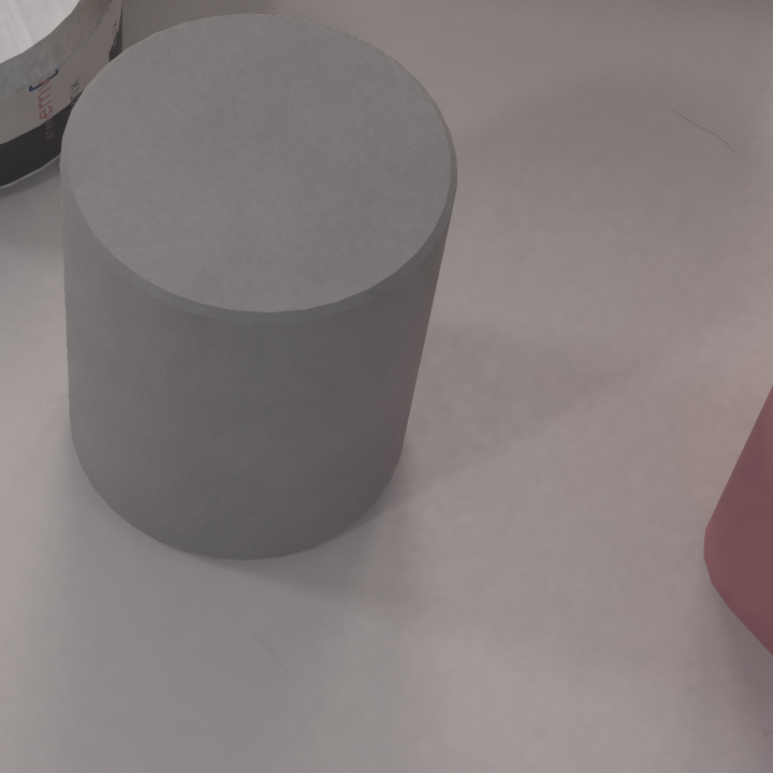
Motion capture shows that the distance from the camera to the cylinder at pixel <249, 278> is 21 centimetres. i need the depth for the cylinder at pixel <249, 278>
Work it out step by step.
Distance = 21.0 cm (from the question)
No estimate is needed, so the answer is 21.0 cm.
